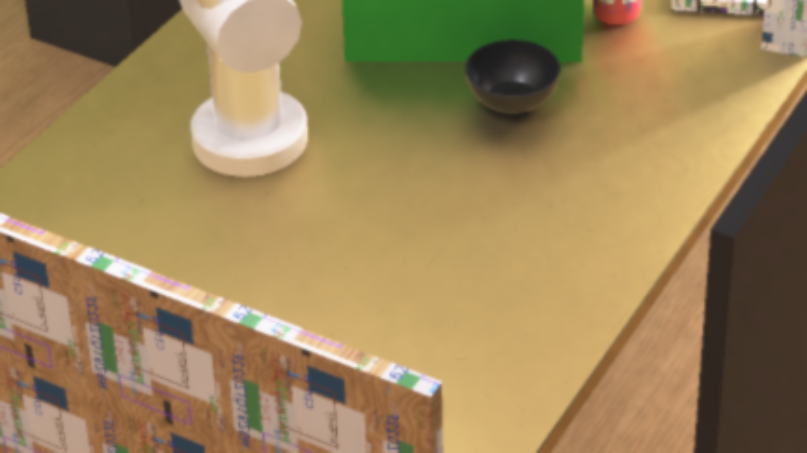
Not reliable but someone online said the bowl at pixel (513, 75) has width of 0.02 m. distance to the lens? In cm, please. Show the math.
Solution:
True size ~ 11.3 cm
Opposite edges: (466, 76), (558, 76)
Apparent size = 558 - 466 = 92 px
Focal length ~ 2210 px
Depth = focal length * true size / apparent size = 2210 * 11.3 / 92 = 271.4 cm
